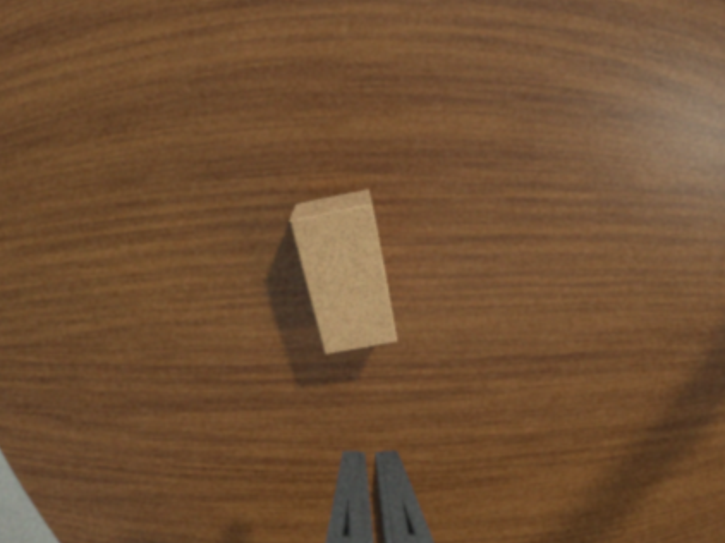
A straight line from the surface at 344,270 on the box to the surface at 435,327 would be 67 mm long.
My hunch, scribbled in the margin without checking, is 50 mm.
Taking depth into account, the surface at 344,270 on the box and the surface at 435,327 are 67 mm apart.
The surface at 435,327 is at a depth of 230 mm.
